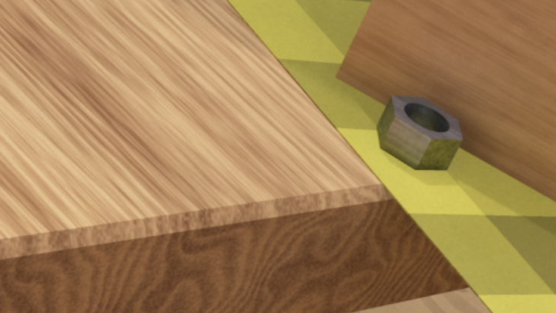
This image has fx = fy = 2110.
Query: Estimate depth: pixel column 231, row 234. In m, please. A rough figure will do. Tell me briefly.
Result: Measured from the camera, pixel column 231, row 234 is 0.33 m away.
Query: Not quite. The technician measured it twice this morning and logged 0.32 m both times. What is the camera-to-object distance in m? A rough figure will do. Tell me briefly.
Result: The camera is separated from pixel column 231, row 234 by 0.32 m.
